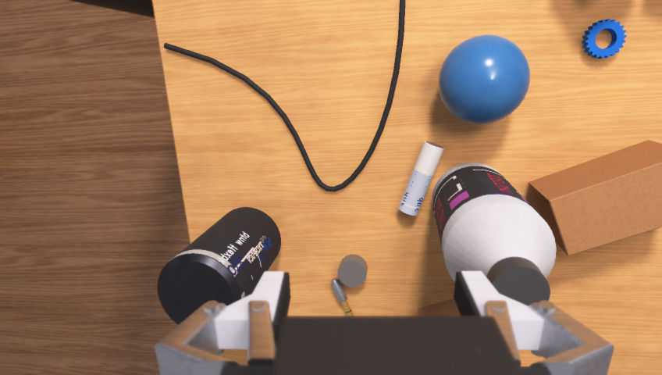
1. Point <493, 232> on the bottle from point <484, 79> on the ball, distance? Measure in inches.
~4.5 inches.
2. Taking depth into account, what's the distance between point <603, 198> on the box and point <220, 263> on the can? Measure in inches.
~11.2 inches.
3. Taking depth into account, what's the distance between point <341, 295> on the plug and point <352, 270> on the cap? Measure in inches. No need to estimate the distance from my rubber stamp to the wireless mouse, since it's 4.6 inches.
~1.3 inches.
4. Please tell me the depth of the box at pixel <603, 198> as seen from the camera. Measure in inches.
~12.8 inches.
